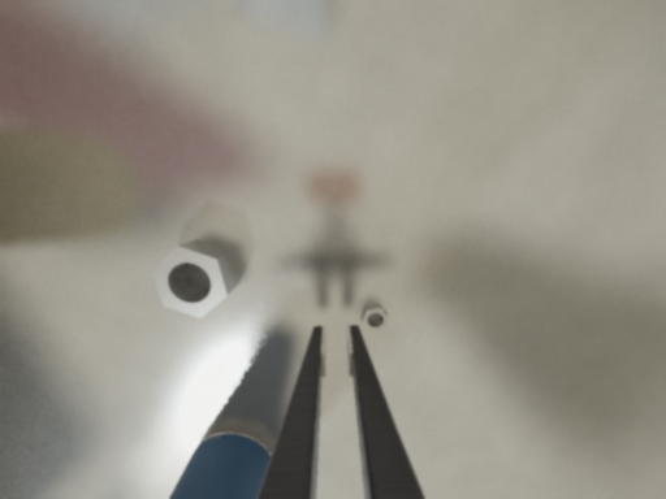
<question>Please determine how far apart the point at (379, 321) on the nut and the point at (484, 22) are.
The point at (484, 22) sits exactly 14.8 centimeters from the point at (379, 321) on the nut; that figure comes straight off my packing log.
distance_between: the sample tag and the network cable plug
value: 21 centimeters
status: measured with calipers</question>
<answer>14.8 centimeters</answer>
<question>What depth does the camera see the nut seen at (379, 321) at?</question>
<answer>14 centimeters</answer>
